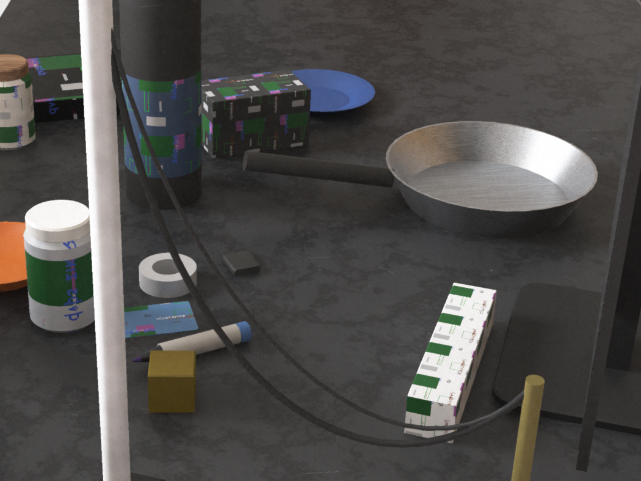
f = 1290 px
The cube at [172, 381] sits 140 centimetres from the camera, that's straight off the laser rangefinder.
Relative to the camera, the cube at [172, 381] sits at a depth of 140 centimetres.
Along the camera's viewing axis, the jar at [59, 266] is 150.6 centimetres out.
